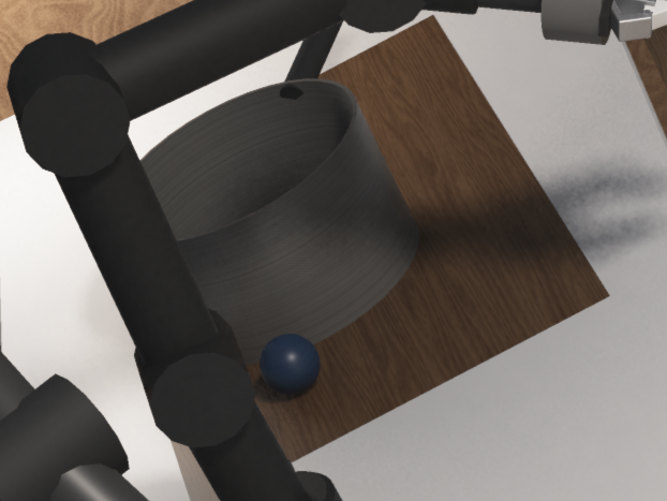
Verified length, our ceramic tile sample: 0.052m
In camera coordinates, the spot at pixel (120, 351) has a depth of 2.63m.
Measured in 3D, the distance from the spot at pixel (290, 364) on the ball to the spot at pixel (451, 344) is 0.11m.
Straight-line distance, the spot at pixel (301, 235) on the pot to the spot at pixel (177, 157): 0.2m.
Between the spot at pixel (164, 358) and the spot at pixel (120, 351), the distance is 0.45m.
